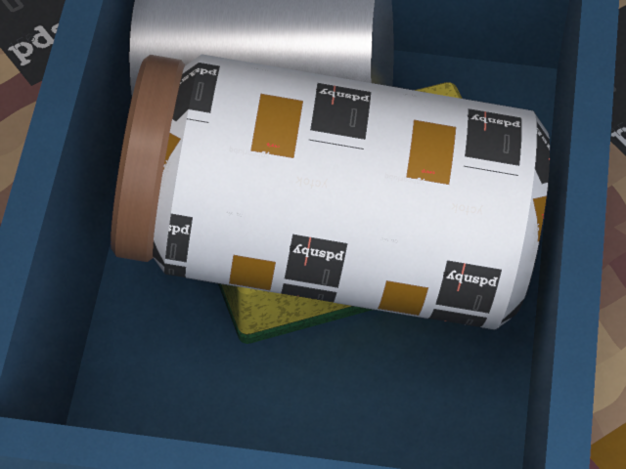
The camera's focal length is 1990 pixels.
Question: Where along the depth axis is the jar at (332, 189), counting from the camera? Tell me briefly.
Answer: It's 67.4 centimetres away.

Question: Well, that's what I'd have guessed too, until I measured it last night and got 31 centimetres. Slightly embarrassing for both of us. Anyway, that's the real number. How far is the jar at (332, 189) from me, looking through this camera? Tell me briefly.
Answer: The depth is 31 centimetres.

